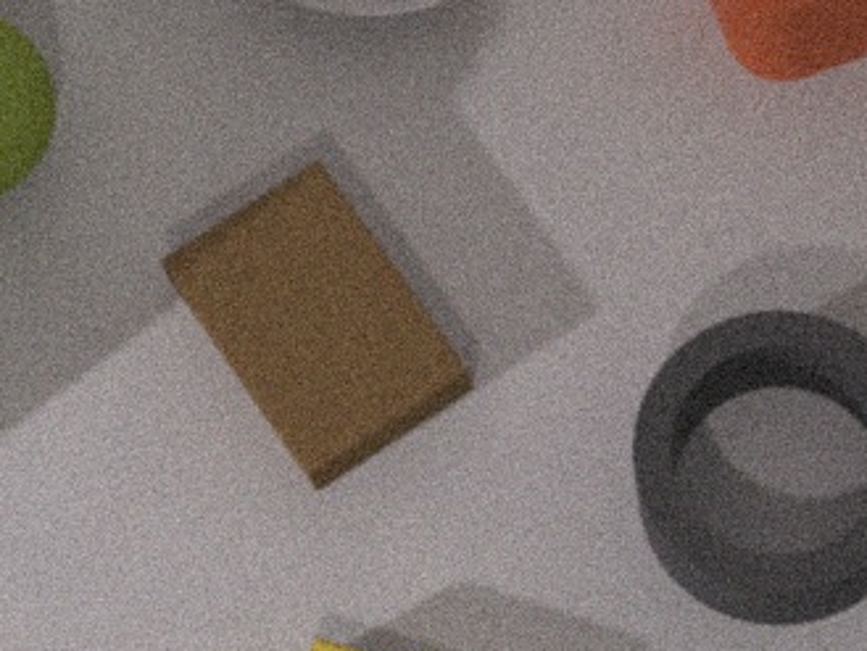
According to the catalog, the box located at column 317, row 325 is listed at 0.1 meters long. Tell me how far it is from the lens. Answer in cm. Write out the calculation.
True span: about 10.0 cm (from the question)
Opposite edges: (240, 211), (396, 437)
Apparent span = sqrt((396 - 240)^2 + (437 - 211)^2) = 275 px
Focal length: about 3920 px
Distance = focal length * true span / apparent span = 3920 * 10.0 / 275 = 142.5 cm
